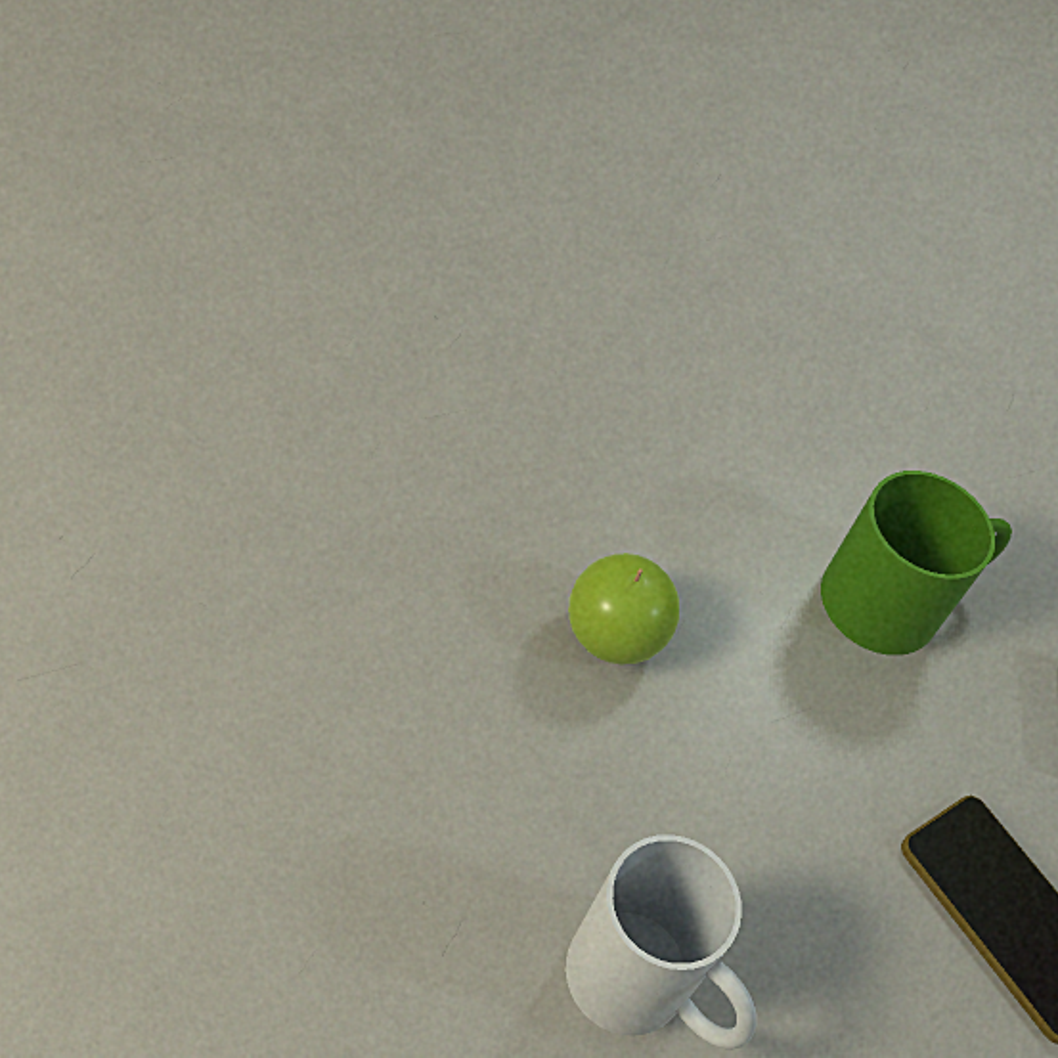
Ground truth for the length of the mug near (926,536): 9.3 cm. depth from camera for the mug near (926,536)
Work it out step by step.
Physical size: about 9.3 cm (your figure)
Edges: (848, 635), (963, 487)
Size in pixels = sqrt((963 - 848)^2 + (635 - 487)^2) = 187 px
Focal length: about 1430 px
Distance = focal length * physical size / size in pixels = 1430 * 9.3 / 187 = 71.1 cm
